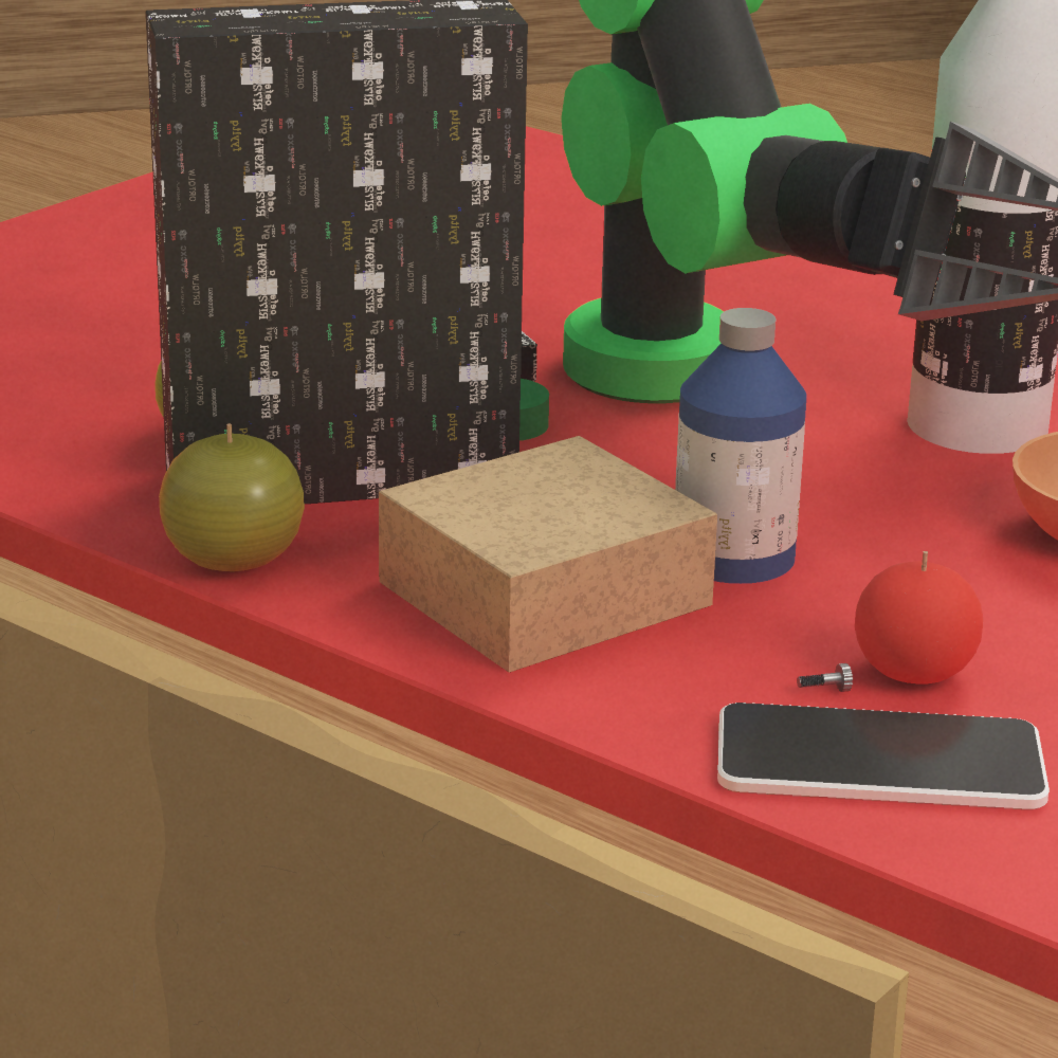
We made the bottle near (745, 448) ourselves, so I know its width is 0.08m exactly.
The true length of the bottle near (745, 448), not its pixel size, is 0.18m.
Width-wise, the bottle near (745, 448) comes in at 0.08m.
